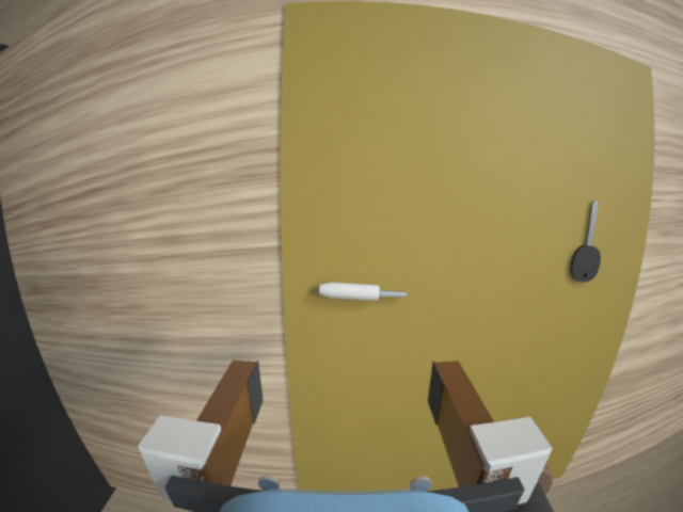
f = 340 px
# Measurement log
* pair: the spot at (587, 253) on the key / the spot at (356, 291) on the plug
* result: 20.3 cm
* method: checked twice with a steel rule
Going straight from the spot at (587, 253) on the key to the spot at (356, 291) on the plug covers 20.3 cm.
